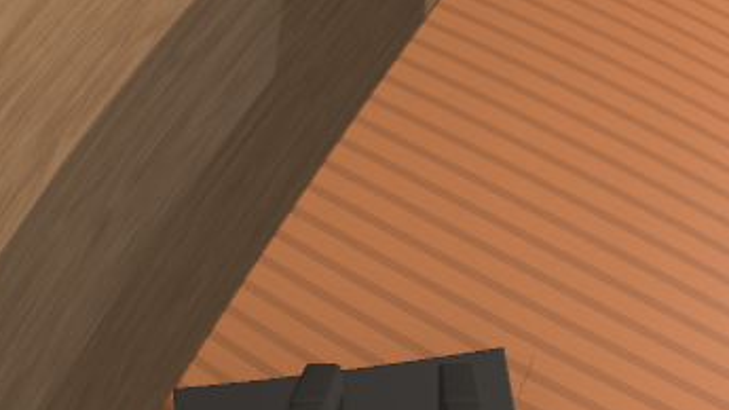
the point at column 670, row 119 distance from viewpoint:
0.279 m
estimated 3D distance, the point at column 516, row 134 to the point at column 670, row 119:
0.071 m
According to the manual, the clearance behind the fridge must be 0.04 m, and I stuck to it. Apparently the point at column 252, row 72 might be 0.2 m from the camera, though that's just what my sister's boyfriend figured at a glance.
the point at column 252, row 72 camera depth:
0.557 m
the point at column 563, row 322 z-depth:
0.25 m
